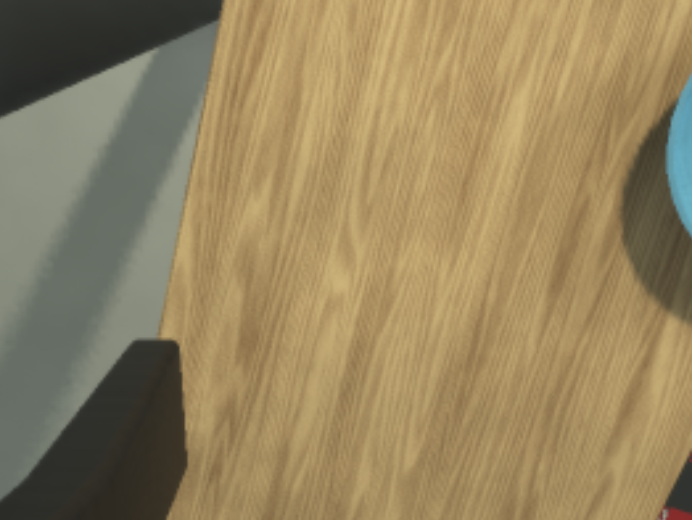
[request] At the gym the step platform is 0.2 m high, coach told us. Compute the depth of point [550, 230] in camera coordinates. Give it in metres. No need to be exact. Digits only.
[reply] 0.39
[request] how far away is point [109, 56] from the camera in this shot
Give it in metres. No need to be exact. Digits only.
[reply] 0.68
